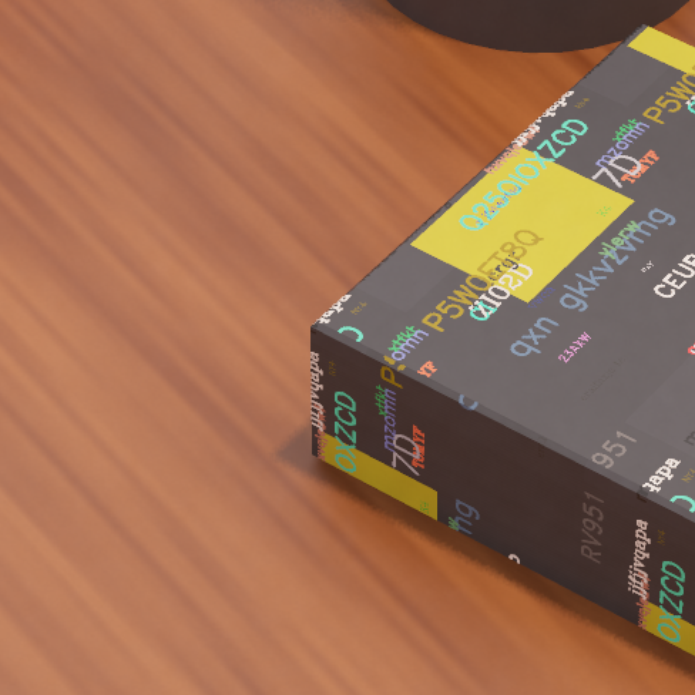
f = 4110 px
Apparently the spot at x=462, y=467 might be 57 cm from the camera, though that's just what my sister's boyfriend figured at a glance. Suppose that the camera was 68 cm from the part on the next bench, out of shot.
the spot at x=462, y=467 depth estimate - 58.4 cm
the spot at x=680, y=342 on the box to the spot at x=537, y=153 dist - 4.5 cm
